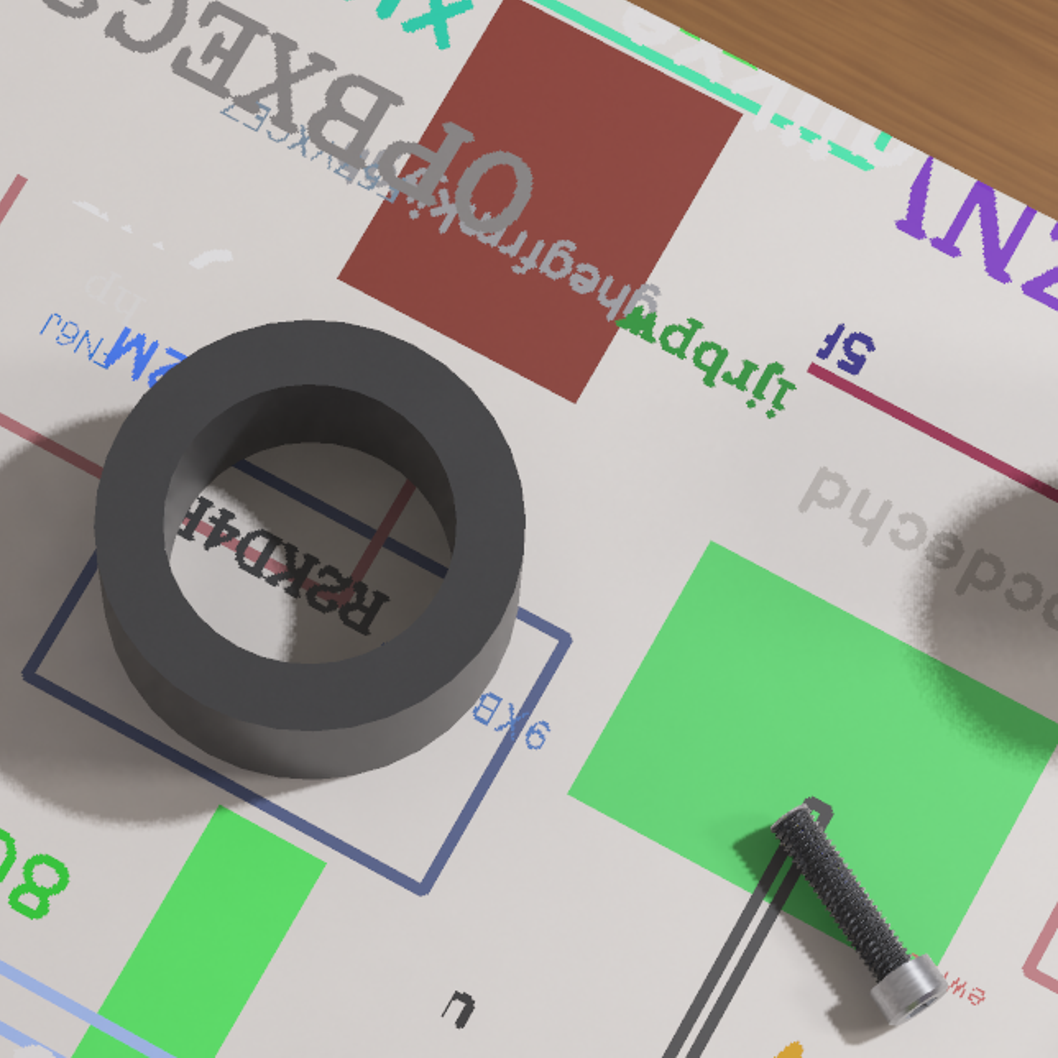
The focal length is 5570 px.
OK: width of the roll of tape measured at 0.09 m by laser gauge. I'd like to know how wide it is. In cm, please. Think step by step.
Physical span = 9.0 cm, as given
No estimate is needed, so the answer is 9.0 cm.
